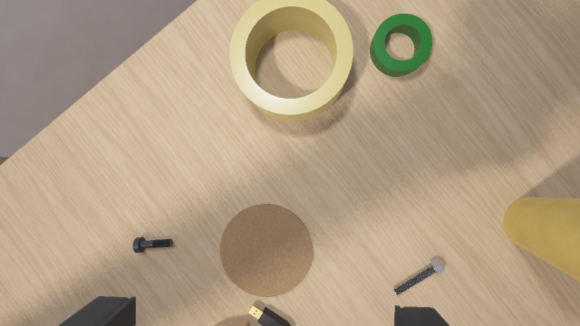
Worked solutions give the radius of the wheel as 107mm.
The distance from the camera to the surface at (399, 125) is 304mm.
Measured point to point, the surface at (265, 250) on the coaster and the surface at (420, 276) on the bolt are 147mm apart.
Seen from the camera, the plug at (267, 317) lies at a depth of 302mm.
